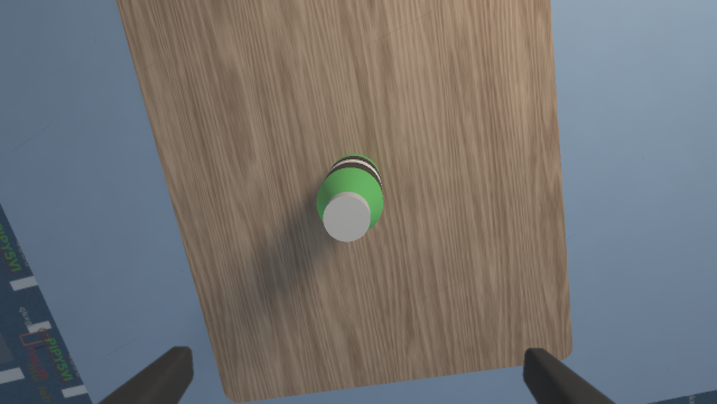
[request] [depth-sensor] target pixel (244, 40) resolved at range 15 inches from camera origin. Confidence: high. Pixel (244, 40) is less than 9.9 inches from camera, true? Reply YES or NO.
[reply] NO
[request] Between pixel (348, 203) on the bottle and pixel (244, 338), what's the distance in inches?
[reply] 9.9 inches
